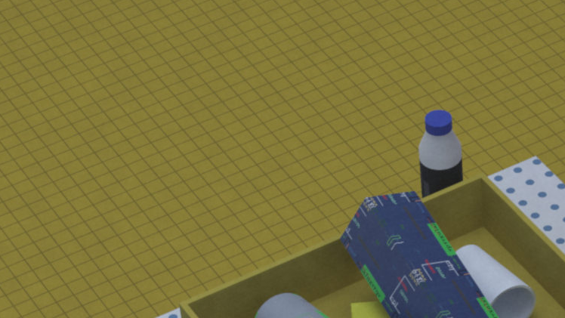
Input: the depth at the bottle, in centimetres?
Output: 304cm
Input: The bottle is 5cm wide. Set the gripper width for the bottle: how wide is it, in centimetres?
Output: 5cm
